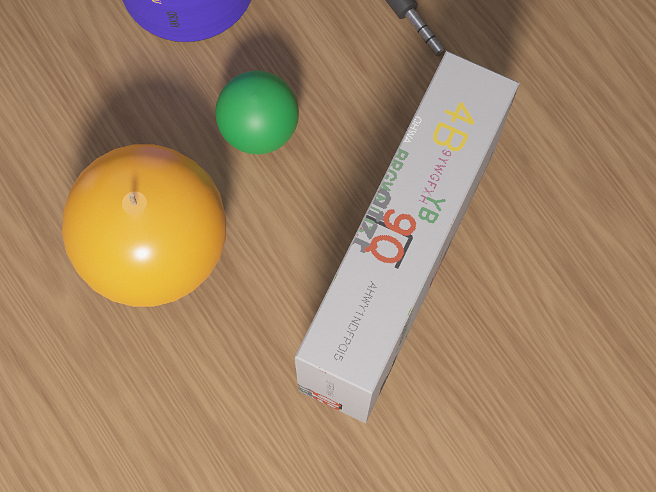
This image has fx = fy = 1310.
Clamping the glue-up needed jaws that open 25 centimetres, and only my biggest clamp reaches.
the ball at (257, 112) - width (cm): 4.2
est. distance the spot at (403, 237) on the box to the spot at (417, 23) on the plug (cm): 16.6
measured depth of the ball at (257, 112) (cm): 65
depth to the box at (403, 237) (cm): 57.9
